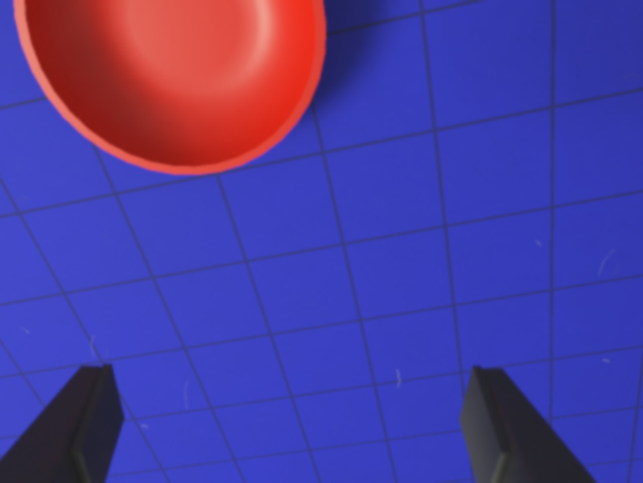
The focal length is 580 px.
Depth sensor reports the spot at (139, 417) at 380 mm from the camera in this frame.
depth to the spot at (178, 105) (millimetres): 259
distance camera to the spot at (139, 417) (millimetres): 380
